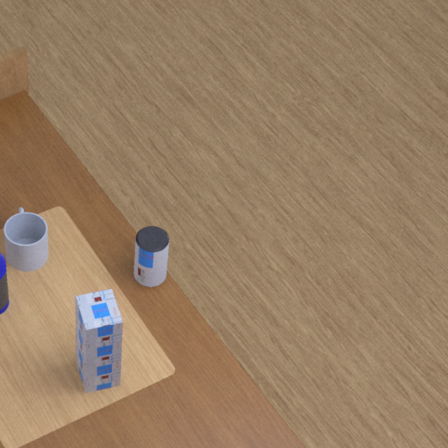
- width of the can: 0.06 metres
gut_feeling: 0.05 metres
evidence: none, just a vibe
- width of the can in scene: 0.06 metres
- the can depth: 2.39 metres
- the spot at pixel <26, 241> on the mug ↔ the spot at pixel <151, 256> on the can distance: 0.3 metres
